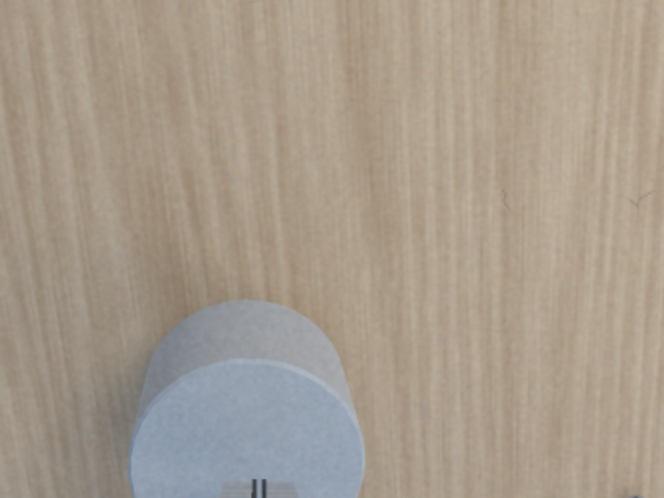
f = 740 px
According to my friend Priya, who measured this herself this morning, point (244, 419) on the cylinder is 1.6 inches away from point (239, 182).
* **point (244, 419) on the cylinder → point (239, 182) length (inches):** 1.6
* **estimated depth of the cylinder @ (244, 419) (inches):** 4.6
